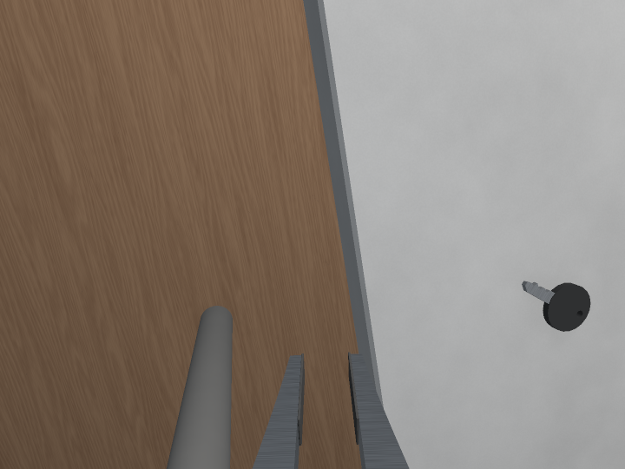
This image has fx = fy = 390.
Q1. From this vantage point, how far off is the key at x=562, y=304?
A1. Estimated at 20.9 centimetres.

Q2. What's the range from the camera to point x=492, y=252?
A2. Depth: 19.9 centimetres.

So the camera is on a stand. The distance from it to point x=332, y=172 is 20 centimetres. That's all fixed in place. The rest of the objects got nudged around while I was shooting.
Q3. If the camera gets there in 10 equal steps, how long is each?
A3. That comes to 2 centimetres.

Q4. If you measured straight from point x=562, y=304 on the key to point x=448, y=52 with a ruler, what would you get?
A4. It comes to 14.6 centimetres.

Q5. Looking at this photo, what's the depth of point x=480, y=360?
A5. The depth is 21.1 centimetres.

